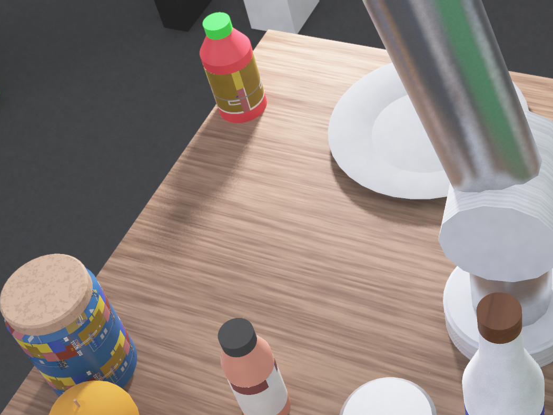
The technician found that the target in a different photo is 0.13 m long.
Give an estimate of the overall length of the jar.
0.122 m or so.
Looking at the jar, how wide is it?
About 0.082 m.
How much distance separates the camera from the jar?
Close to 0.829 m.
